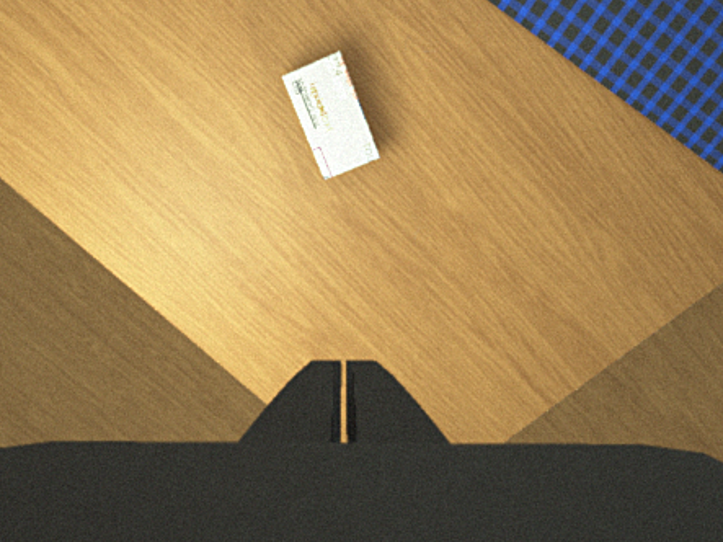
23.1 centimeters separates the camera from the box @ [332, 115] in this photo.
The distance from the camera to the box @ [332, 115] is 23.1 centimeters.
